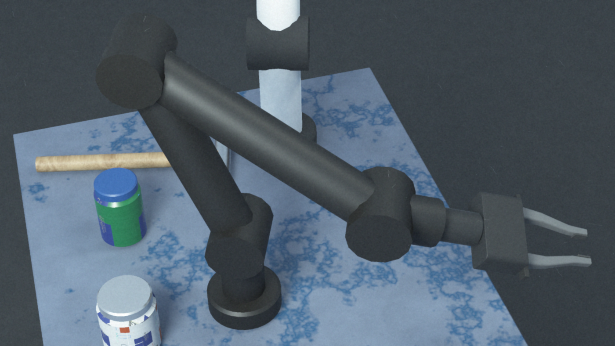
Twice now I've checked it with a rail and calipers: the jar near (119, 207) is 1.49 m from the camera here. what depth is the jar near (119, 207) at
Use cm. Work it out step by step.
Distance = 149.0 cm (from the question)
Answer: 149.0 cm
